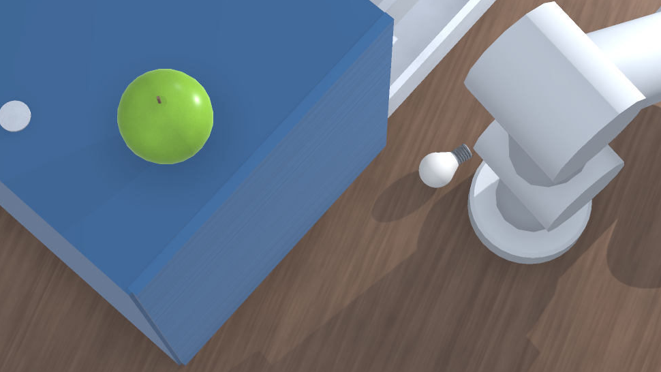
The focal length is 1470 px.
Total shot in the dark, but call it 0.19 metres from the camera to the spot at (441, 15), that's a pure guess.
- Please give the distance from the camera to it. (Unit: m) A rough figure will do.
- approximately 1.53 metres
